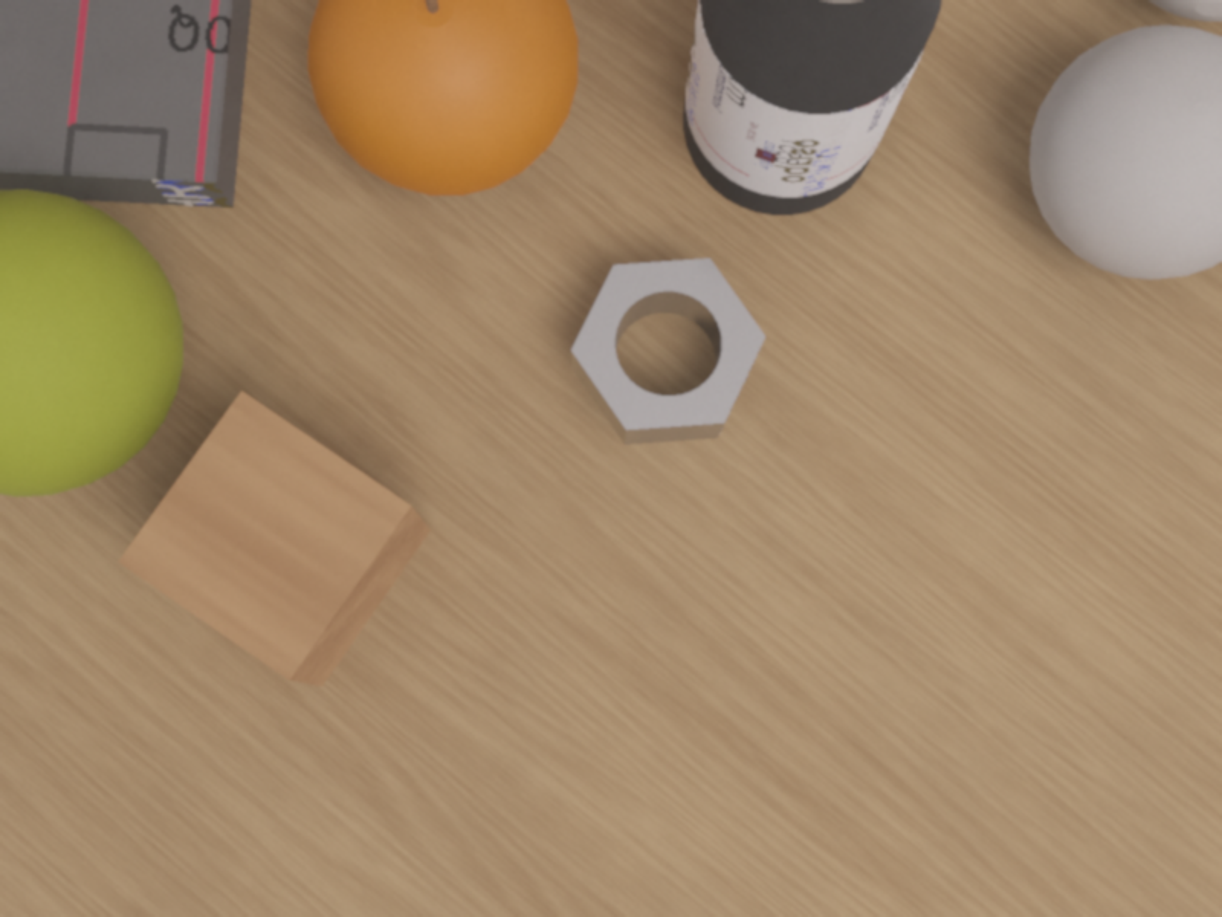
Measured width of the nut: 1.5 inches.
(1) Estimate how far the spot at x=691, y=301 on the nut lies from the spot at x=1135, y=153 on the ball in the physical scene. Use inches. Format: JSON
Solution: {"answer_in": 4}
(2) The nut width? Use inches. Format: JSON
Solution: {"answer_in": 1.5}
